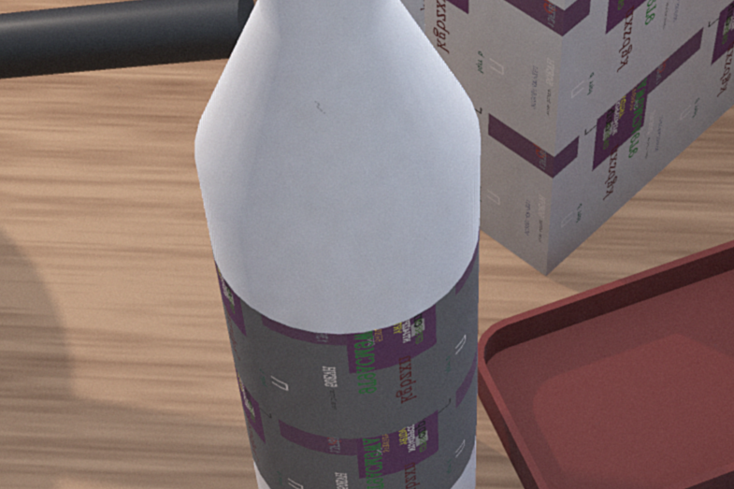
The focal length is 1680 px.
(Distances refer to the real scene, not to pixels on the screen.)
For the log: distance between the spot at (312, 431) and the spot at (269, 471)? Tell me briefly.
My estimate is 1.9 inches.
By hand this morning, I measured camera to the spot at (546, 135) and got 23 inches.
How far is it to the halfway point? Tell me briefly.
It works out to 11.5 inches.
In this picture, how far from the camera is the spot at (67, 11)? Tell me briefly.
21.8 inches from the camera.
